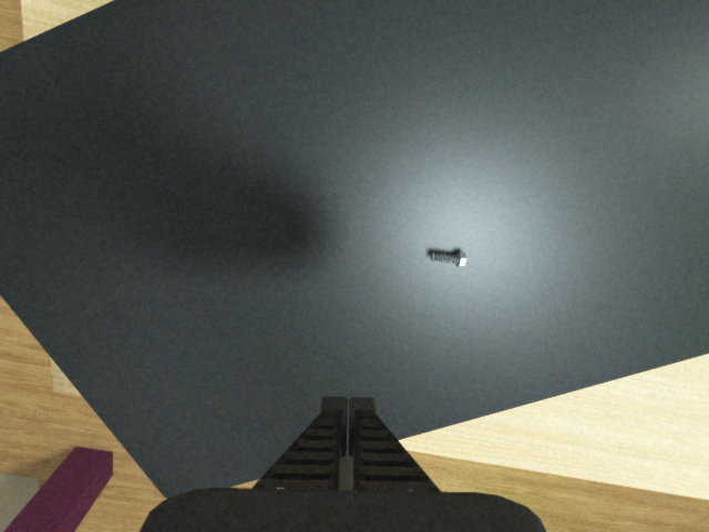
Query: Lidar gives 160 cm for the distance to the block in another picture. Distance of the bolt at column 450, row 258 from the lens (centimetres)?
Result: The camera is separated from the bolt at column 450, row 258 by 23.3 cm.
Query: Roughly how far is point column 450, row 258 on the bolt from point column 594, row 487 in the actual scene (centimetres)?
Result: A straight line from point column 450, row 258 on the bolt to point column 594, row 487 would be 211.8 cm long.
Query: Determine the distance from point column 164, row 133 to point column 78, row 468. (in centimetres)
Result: As the crow flies, point column 164, row 133 to point column 78, row 468 is 185.1 cm.
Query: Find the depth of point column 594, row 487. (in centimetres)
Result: The range from the camera to point column 594, row 487 is 169.8 cm.
